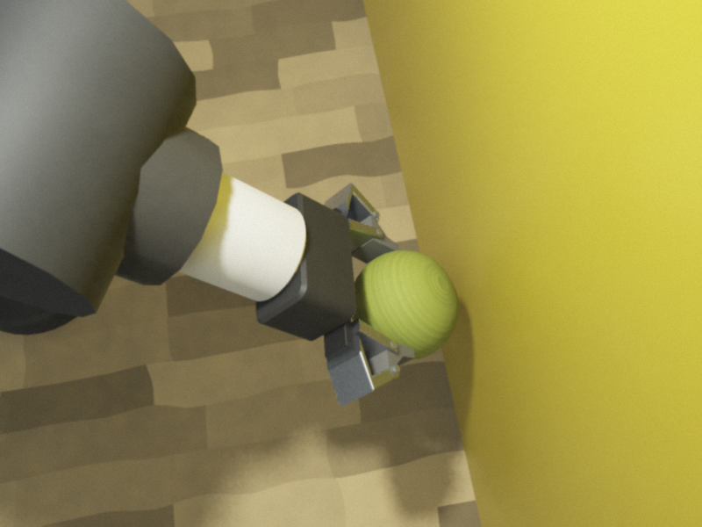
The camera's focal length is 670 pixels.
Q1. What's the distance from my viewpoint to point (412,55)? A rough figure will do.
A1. 52 cm

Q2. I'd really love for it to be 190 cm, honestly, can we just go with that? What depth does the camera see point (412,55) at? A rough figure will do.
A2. 52 cm

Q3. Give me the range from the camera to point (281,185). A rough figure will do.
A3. 67 cm

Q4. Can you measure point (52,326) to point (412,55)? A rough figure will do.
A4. 39 cm

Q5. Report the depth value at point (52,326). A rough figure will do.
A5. 61 cm

